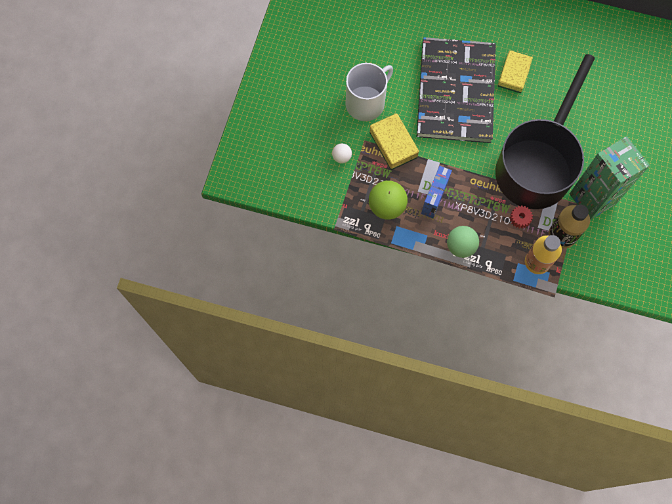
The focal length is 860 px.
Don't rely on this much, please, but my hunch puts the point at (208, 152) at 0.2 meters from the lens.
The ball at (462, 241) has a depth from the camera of 1.8 meters.
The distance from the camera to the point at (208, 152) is 2.6 meters.
